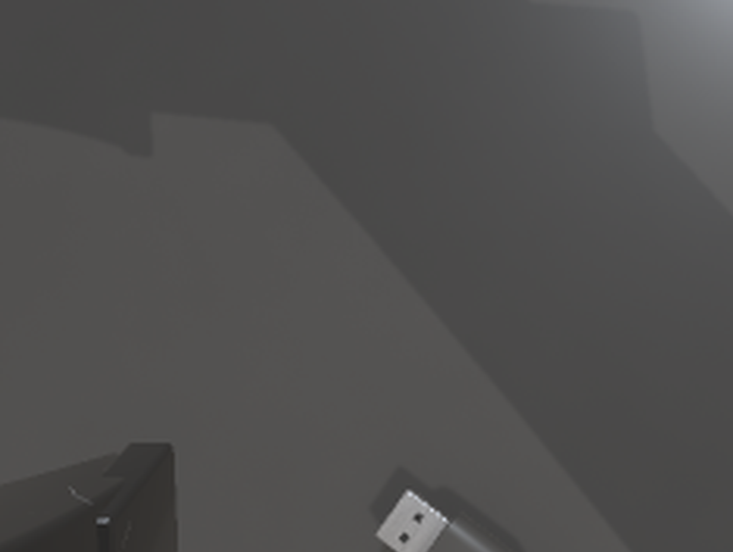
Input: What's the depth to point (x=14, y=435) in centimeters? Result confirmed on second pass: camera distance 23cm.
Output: 23cm.
